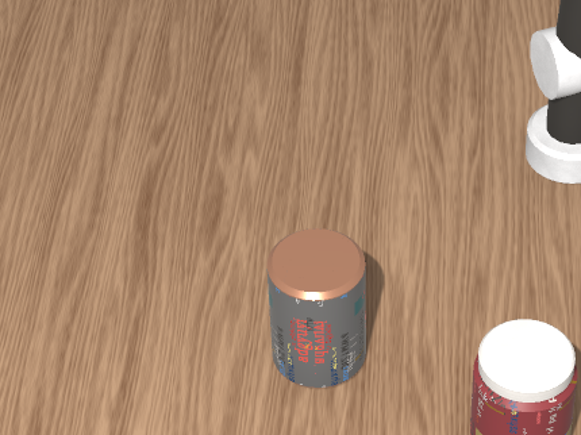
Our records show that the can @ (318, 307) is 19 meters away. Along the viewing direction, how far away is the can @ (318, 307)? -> About 1.4 meters, going by the photo. Is 19 meters a typo?
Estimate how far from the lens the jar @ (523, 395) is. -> 1.3 meters.
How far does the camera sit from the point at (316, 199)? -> 1.6 meters.
